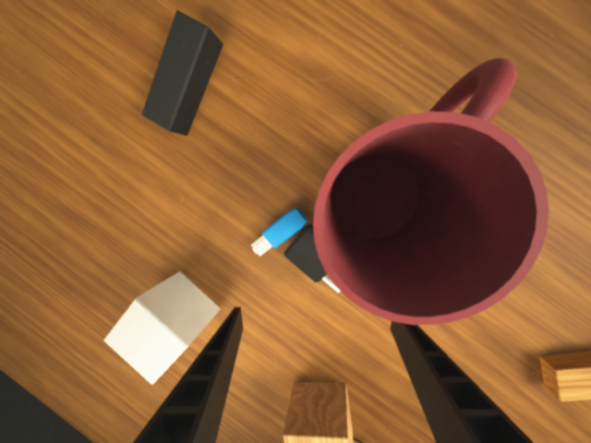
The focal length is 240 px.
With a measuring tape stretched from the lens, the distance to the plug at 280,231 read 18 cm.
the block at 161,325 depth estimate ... 16.8 cm
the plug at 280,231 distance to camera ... 18 cm
